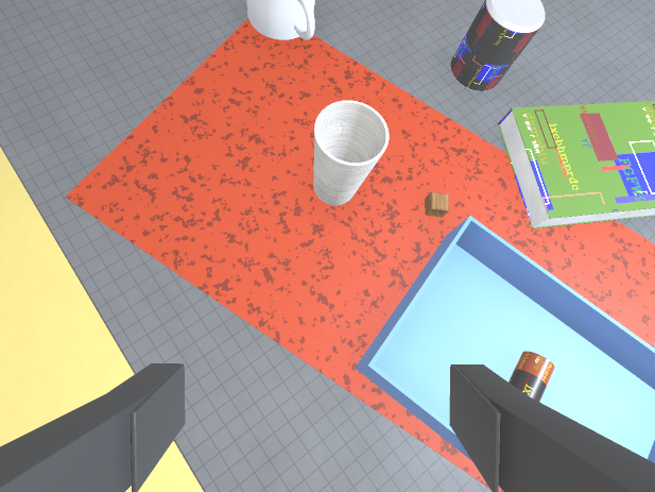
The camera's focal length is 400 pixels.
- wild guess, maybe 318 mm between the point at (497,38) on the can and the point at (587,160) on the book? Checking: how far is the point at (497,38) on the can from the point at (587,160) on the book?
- About 190 mm
